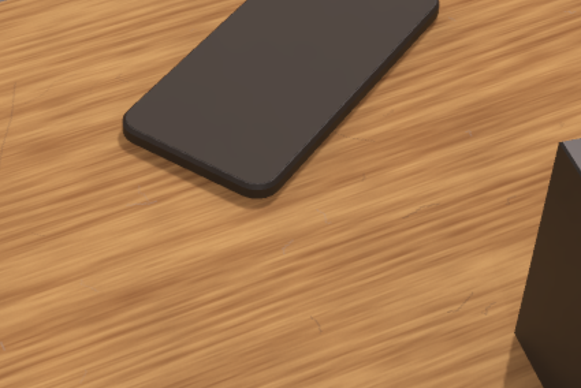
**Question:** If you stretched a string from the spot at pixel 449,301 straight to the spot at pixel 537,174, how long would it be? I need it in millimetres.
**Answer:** 82 millimetres

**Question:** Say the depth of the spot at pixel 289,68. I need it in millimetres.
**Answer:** 647 millimetres

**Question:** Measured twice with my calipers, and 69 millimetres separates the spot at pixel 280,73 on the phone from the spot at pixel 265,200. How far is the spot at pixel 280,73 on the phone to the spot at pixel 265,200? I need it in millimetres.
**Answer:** 69 millimetres

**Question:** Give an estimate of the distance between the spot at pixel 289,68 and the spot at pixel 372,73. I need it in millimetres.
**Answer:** 36 millimetres

